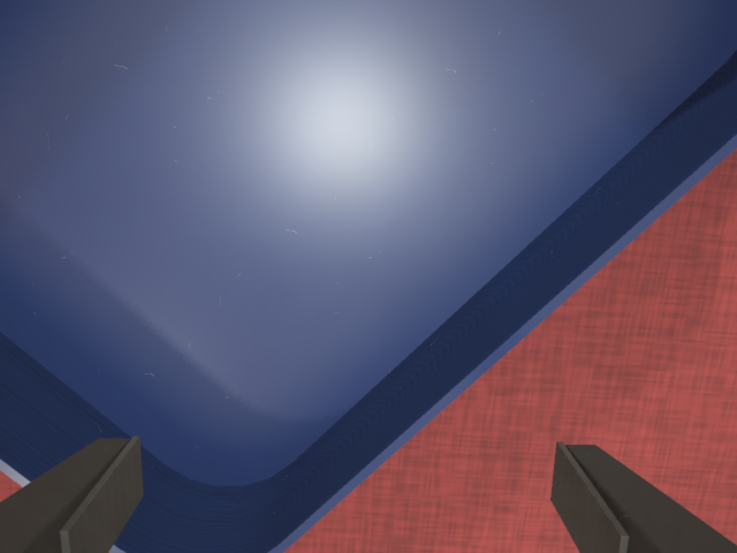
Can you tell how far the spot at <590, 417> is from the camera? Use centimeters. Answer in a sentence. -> The depth is 17.6 cm.
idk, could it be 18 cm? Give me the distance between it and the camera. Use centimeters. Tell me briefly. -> About 17.6 cm from the camera.
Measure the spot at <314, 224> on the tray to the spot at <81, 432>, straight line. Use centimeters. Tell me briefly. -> approx 8.4 cm
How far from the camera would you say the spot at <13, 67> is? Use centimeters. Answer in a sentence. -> It's about 14.3 cm away.
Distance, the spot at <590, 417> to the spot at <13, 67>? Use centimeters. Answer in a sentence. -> I'd say 18.5 cm.
